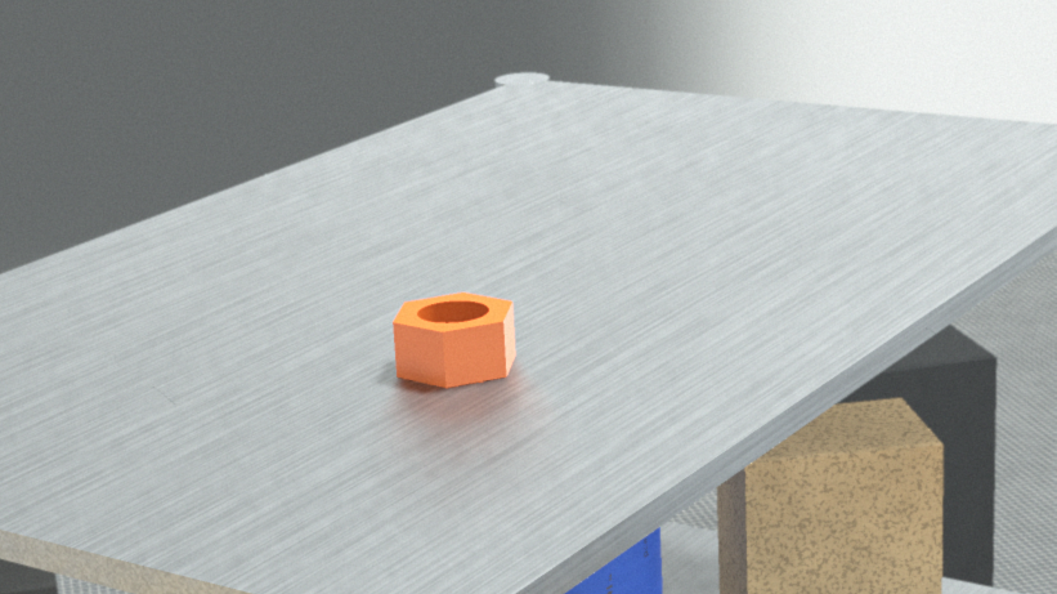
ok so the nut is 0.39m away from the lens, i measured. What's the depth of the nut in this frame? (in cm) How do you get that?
Depth ≈ 39.0 cm (from the question)
No estimate is needed, so the answer is 39.0 cm.
